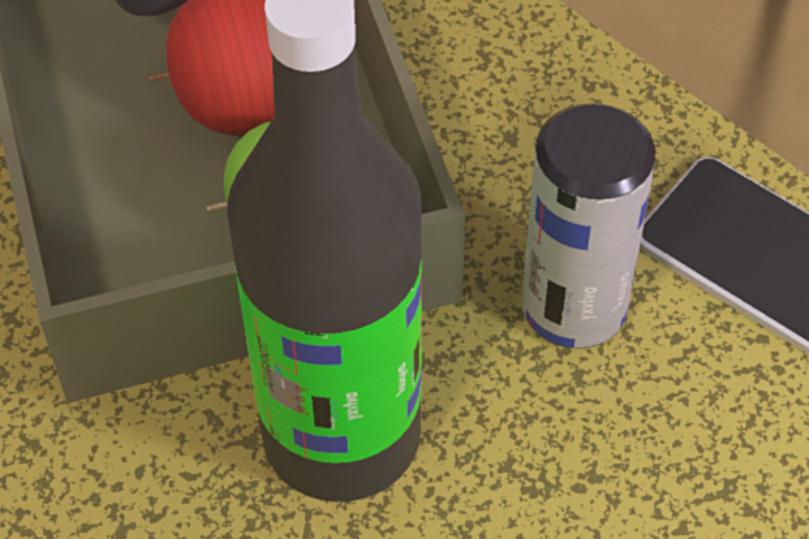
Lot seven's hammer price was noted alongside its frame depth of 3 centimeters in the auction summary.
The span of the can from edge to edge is 5.1 centimeters.
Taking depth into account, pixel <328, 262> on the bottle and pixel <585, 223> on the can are 15.7 centimeters apart.
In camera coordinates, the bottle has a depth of 65.7 centimeters.
